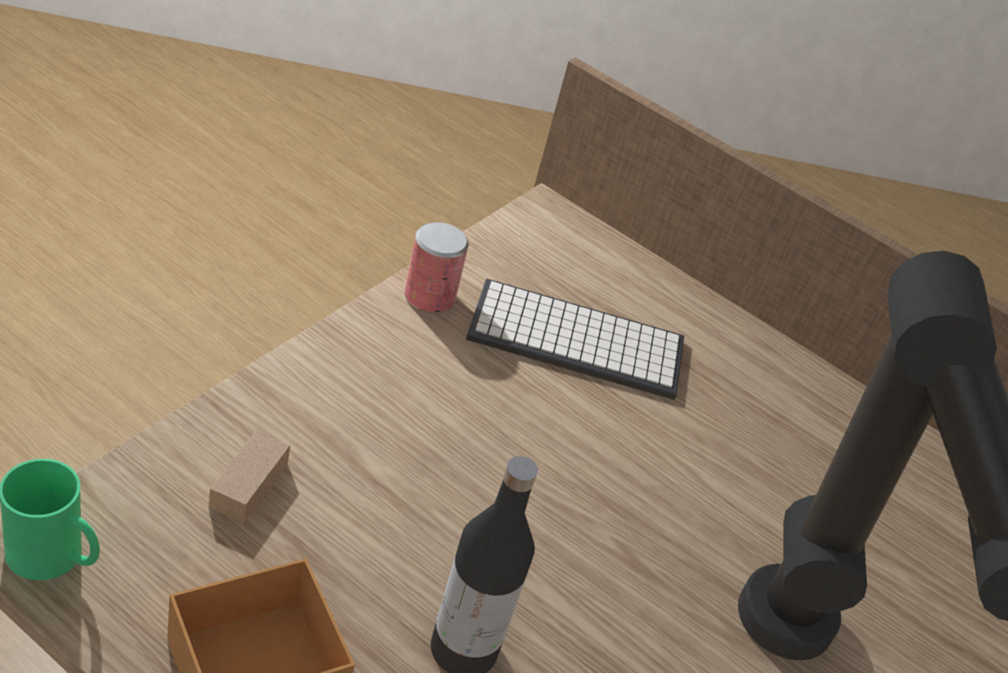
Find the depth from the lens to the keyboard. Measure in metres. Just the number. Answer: 1.81
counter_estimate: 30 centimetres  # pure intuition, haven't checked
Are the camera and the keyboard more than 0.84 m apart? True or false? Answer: true
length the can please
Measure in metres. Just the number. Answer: 0.12
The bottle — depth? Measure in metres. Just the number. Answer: 1.27
